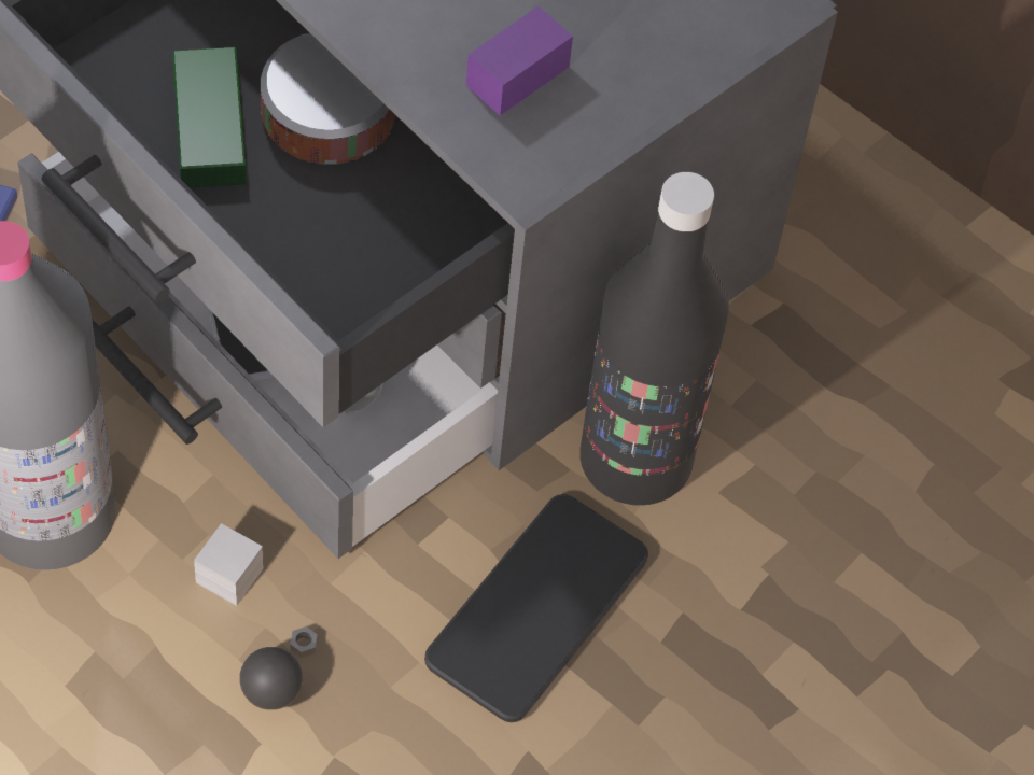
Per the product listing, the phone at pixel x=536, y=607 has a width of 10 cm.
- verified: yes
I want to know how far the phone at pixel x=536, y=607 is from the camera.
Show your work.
True span = 10.0 cm (given)
Edges: (491, 571), (582, 643)
Span in the image = √((582 - 491)² + (643 - 571)²) = 116 px
Focal length ≈ 2760 px
Distance from the camera = focal length × true span / span in the image = 2760 × 10.0 / 116 = 237.9 cm
